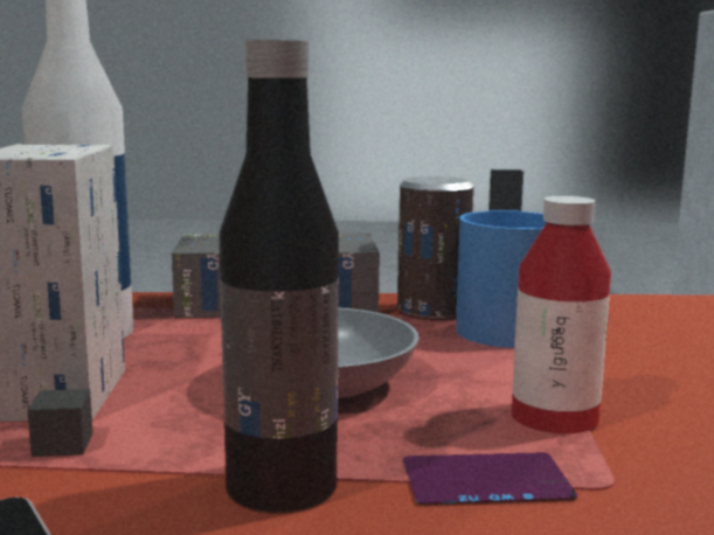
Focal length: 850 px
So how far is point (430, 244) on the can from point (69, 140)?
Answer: 12.1 in
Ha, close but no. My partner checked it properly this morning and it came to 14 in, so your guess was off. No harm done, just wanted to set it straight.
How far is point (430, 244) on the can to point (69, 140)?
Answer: 14 in
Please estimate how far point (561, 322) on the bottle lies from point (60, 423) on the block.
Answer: 13.5 in
